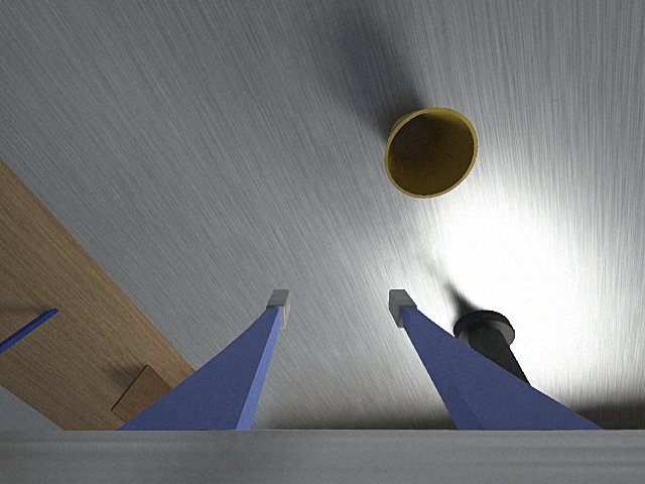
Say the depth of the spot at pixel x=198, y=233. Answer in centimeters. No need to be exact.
46

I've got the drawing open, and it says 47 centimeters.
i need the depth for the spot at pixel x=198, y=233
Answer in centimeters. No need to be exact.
47

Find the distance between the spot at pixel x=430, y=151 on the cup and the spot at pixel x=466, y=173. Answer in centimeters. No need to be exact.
10

